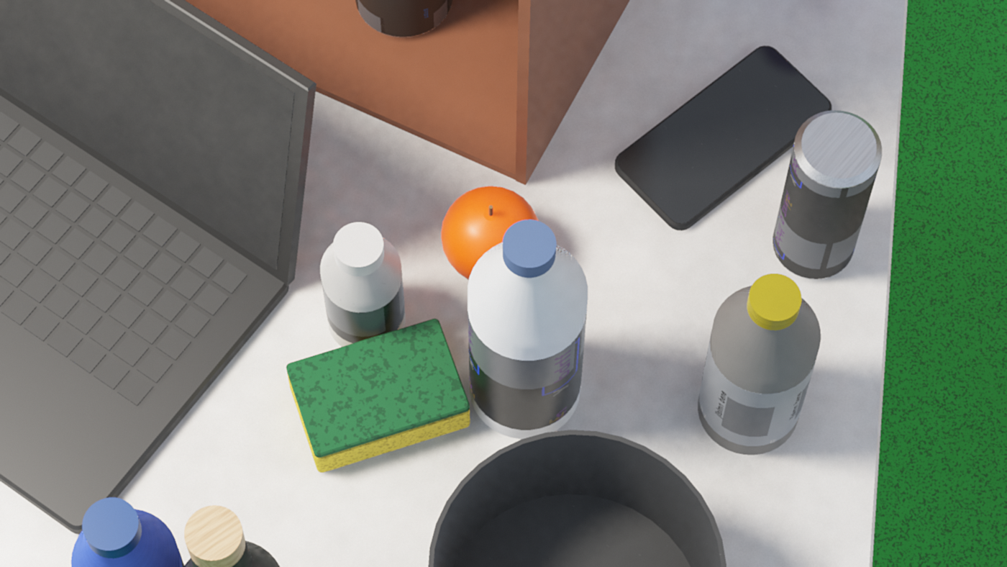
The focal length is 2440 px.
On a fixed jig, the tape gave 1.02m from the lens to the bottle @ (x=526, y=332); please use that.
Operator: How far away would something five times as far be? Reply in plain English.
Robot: Going by the figure you gave, it's 5.1m.
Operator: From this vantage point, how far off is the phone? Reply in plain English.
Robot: The depth is 1.18m.
